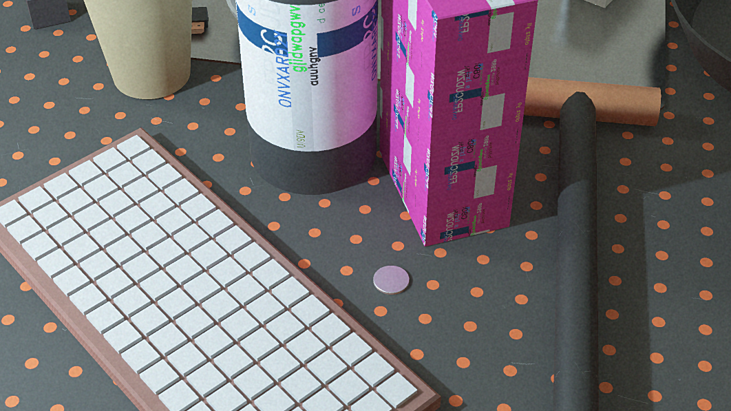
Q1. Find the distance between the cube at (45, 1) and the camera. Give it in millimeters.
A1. 898mm

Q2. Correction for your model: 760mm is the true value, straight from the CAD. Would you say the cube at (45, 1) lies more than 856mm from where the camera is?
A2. no

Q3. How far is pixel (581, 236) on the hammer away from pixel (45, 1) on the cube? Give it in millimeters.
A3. 385mm

